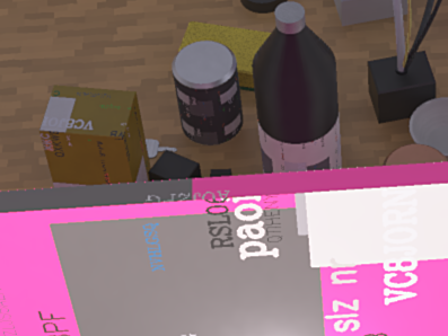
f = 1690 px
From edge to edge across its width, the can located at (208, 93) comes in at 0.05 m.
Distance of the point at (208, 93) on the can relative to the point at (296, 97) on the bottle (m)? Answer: 0.15
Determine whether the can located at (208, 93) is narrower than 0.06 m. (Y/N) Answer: Y
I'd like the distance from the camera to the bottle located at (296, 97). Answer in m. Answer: 1.24
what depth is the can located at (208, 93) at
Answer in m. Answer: 1.37
